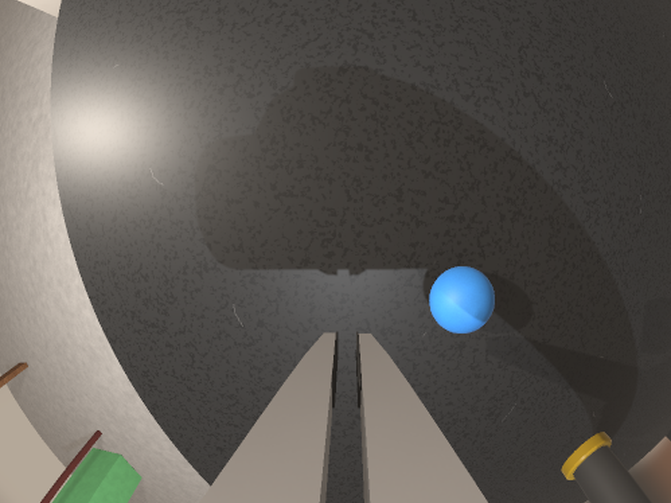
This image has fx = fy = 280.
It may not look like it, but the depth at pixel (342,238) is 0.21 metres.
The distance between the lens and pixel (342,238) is 0.21 metres.
